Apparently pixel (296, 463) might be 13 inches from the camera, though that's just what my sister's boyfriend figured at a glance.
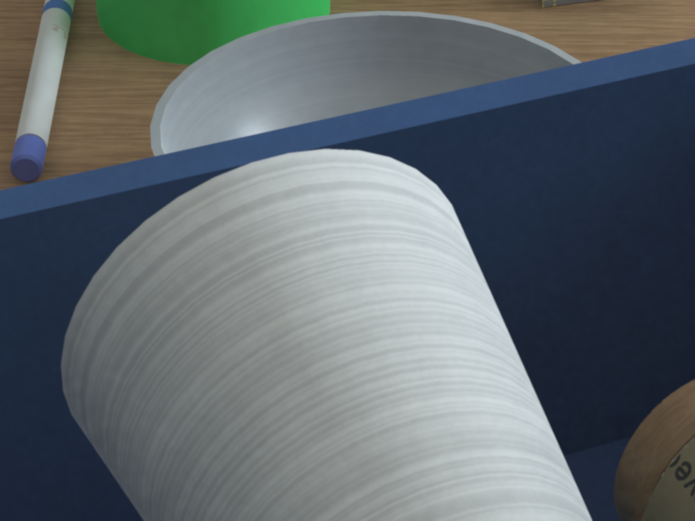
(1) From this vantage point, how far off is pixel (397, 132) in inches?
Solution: around 20.9 inches
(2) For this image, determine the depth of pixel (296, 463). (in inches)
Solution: around 15.7 inches
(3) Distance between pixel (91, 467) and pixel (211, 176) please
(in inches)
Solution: around 3.3 inches
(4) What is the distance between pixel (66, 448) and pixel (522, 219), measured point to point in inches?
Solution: around 5 inches
